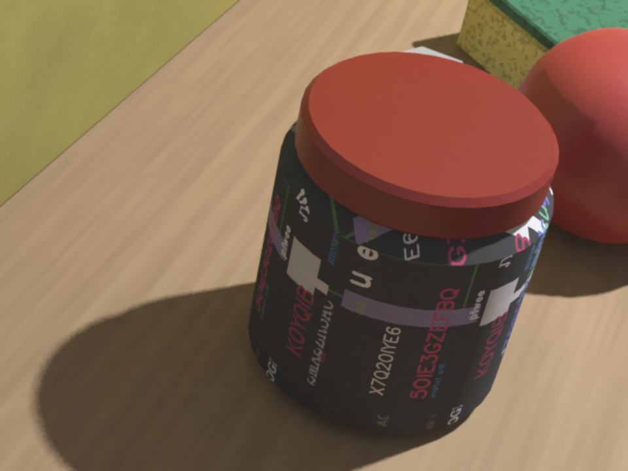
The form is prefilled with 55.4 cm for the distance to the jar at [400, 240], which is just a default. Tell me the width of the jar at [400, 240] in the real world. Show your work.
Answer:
Distance from the camera ≈ 42.6 cm
Opposite edges: (271, 199), (527, 285)
Size in the image = √((527 - 271)² + (285 - 199)²) = 270 px
Focal length ≈ 1410 px
Physical size = distance from the camera × size in the image / focal length = 42.6 × 270 / 1410 = 8.2 cm
